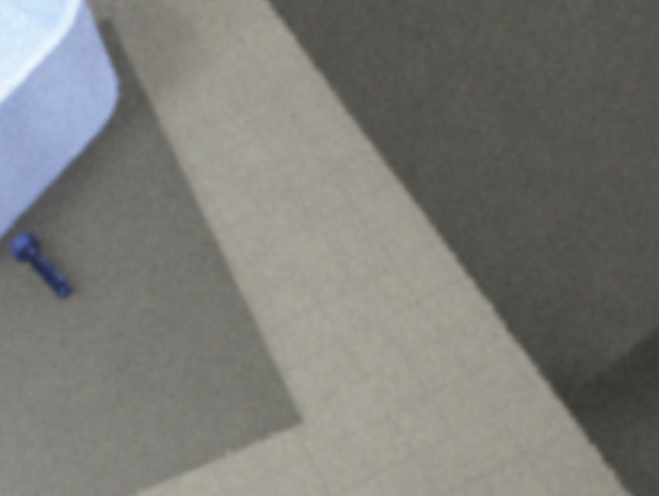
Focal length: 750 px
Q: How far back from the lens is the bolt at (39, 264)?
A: 40.3 centimetres
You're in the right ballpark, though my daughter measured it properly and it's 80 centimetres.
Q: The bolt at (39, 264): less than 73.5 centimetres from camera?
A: nope
